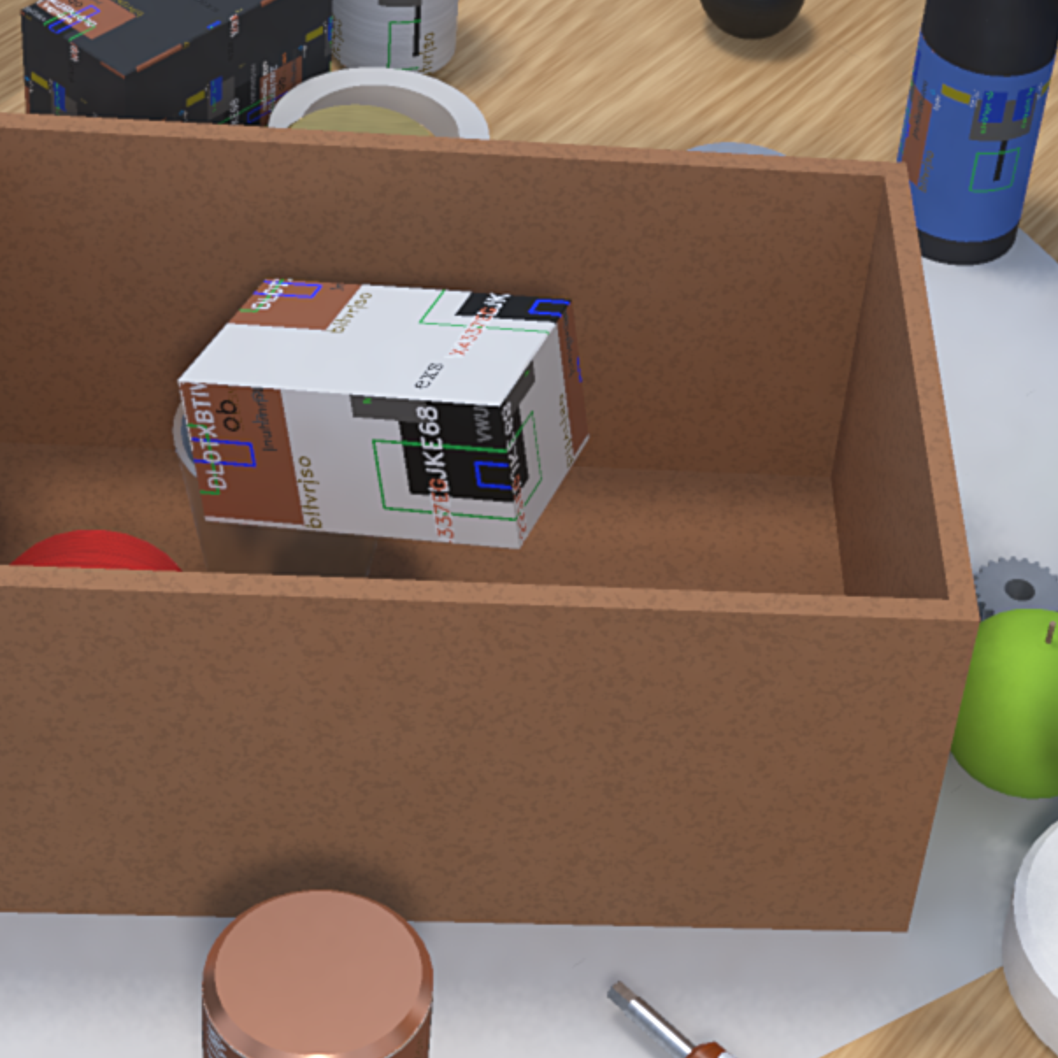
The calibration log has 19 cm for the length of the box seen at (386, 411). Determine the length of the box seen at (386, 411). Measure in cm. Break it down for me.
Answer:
True size = 19.0 cm (as stated)
There's nothing to calculate: the length is 19.0 cm.
